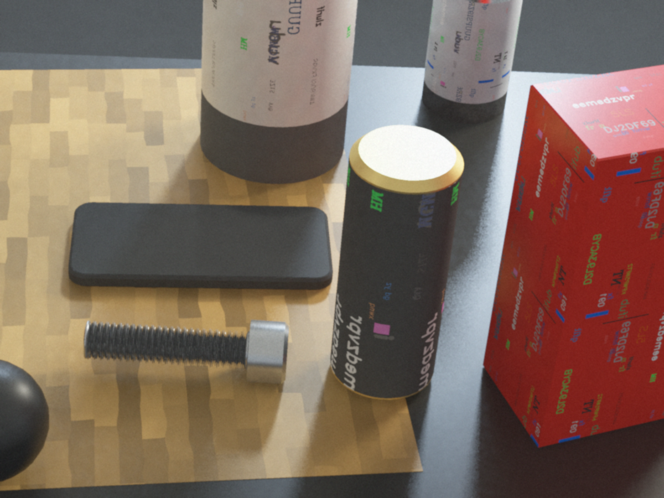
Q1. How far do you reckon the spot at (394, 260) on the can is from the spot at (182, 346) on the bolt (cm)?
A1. 12.2 cm

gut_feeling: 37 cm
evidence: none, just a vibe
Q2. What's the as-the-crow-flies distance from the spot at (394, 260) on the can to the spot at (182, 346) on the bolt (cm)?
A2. 12.2 cm

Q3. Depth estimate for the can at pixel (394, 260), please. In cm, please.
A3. 73.9 cm

